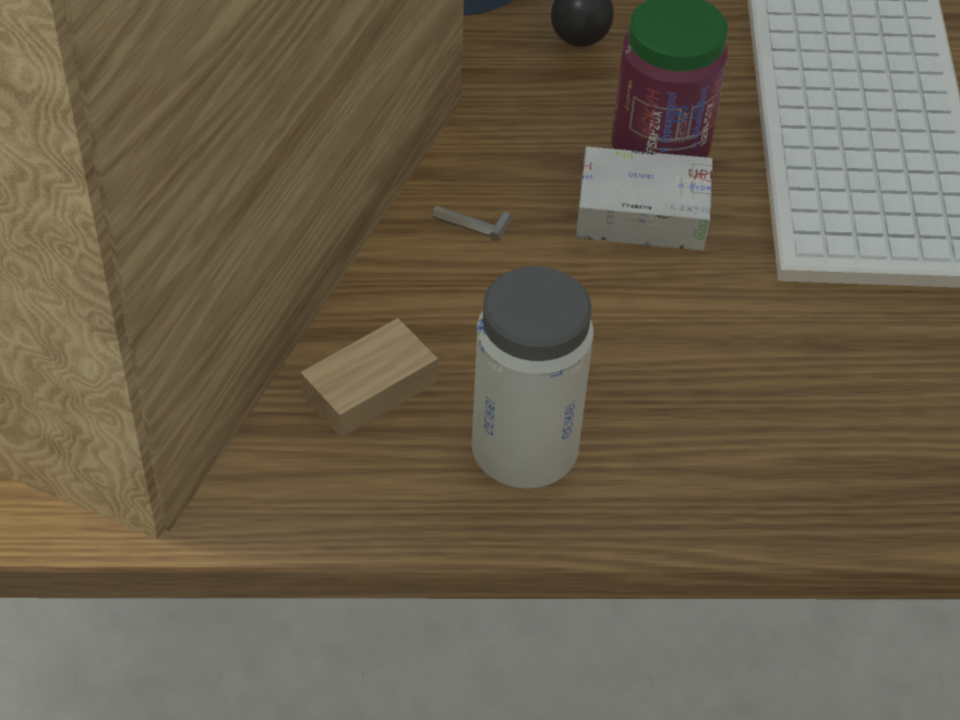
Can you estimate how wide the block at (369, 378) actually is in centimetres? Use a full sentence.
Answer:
The width across the block at (369, 378) works out to 4.4 centimeters.
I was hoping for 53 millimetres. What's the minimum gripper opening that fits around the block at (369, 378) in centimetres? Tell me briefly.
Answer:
The true width of the block at (369, 378) is 4.4 centimeters.
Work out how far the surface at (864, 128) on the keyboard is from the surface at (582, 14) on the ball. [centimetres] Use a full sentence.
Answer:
In the real scene, the surface at (864, 128) on the keyboard and the surface at (582, 14) on the ball are separated by 20.1 centimeters, point to point.
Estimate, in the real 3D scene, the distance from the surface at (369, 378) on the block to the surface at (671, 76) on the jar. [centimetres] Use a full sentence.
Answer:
The Euclidean distance from the surface at (369, 378) on the block to the surface at (671, 76) on the jar measures 26.5 centimeters.
